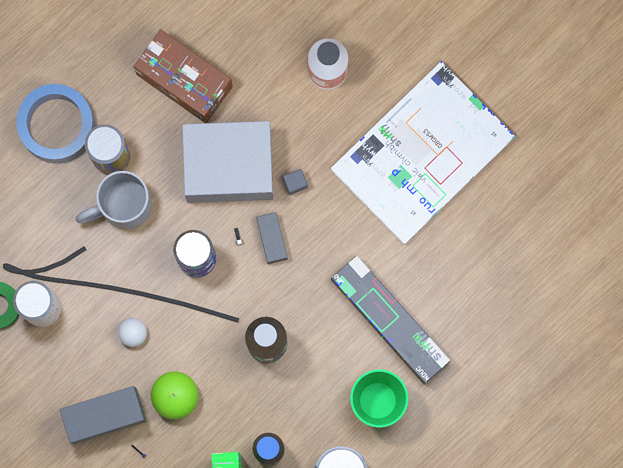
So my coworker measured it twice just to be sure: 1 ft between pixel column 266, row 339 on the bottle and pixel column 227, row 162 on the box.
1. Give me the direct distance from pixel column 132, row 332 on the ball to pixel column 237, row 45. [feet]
1.6 ft
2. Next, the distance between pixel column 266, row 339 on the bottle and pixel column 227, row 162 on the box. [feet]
1 ft
